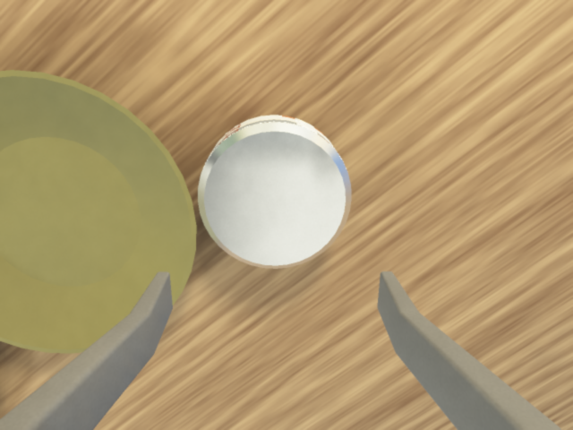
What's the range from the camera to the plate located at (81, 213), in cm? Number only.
27.5
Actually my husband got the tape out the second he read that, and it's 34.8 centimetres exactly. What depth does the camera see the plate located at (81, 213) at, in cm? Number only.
34.8
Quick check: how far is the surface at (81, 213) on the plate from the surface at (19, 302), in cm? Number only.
9.3
